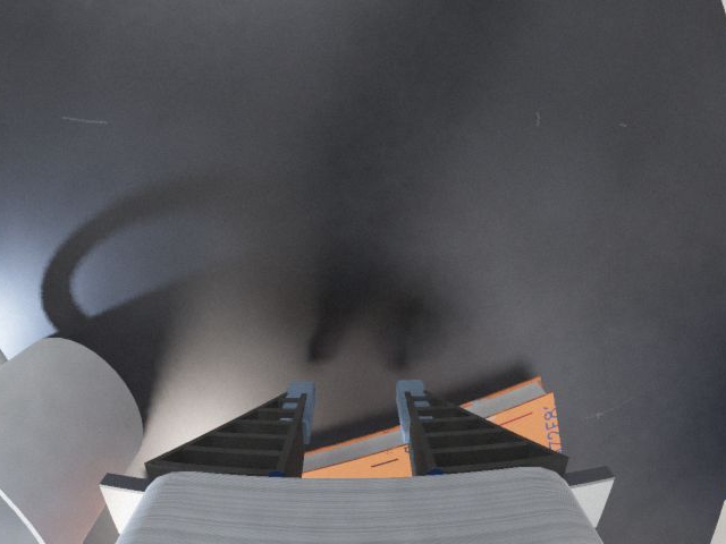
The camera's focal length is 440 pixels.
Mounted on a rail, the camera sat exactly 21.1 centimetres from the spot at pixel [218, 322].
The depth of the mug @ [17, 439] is 13.6 centimetres.
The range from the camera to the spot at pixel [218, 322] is 21.1 centimetres.
